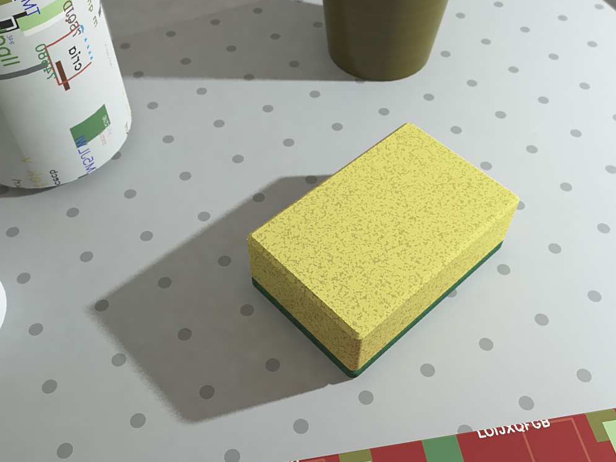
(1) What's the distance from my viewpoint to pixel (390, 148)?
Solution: 307 millimetres.
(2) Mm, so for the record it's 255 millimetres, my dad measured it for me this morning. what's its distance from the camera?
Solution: 255 millimetres.
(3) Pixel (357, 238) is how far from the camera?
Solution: 230 millimetres.
